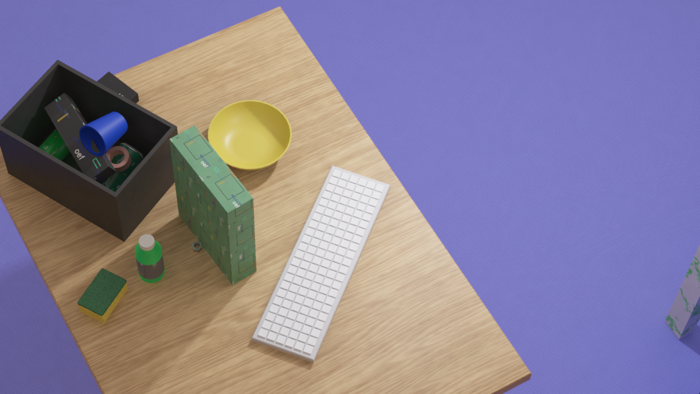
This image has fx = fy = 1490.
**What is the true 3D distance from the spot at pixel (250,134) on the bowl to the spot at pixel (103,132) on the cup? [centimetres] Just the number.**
36

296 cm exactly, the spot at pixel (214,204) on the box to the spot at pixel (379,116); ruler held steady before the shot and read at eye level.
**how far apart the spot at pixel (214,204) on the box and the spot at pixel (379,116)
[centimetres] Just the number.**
296

